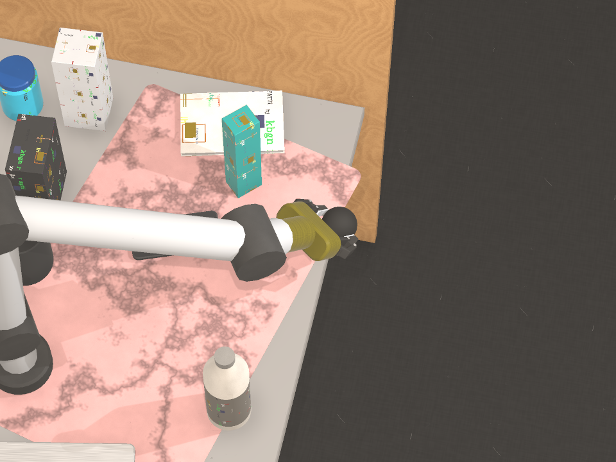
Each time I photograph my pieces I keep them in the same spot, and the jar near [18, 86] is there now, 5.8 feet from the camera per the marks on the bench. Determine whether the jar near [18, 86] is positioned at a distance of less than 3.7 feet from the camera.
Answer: No
